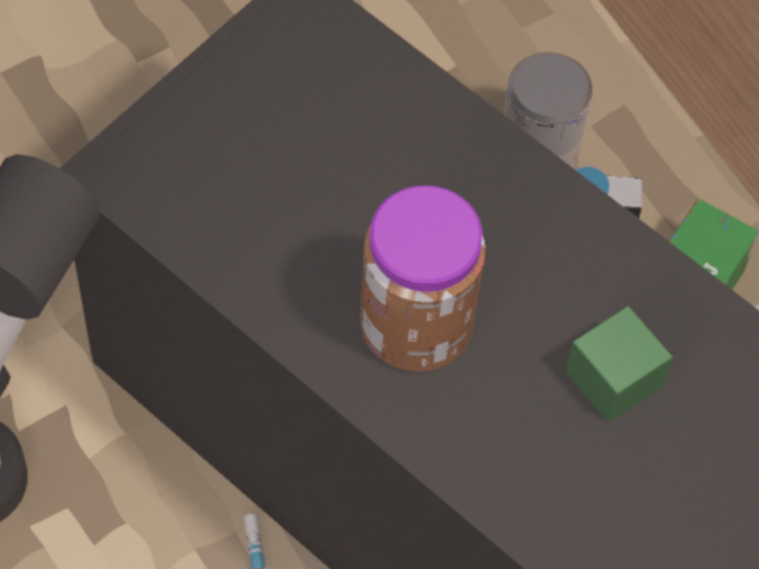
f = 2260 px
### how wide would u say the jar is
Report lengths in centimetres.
Somewhere near 7cm.

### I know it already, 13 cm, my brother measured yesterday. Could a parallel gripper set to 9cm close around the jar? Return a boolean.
false

